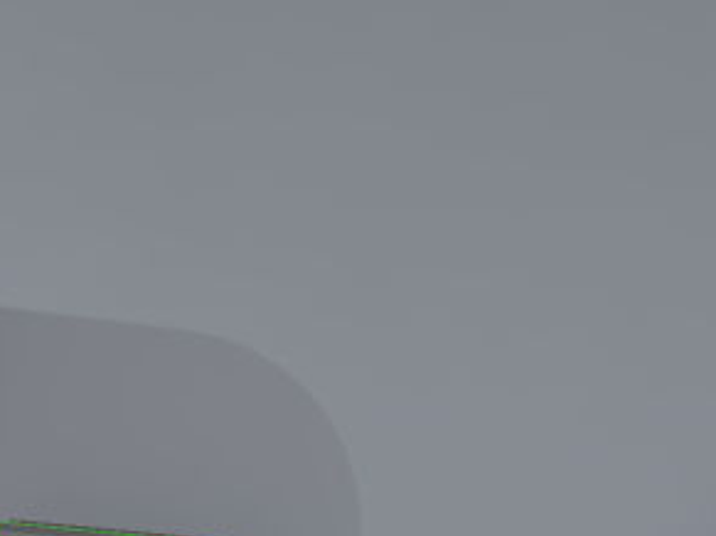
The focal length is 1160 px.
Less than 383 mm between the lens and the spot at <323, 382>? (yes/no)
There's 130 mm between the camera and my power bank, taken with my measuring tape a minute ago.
Yes.
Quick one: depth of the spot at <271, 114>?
353 mm.
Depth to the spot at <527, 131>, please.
344 mm.
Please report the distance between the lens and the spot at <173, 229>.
337 mm.
